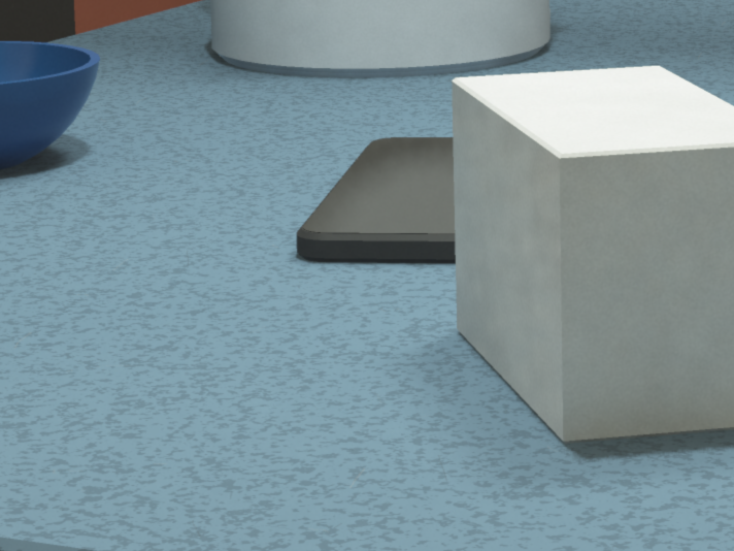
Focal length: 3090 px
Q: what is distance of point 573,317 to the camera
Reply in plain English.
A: The camera is separated from point 573,317 by 0.661 m.
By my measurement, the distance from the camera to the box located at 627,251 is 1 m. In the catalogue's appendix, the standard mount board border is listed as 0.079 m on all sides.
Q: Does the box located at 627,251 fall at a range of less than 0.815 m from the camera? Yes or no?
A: no
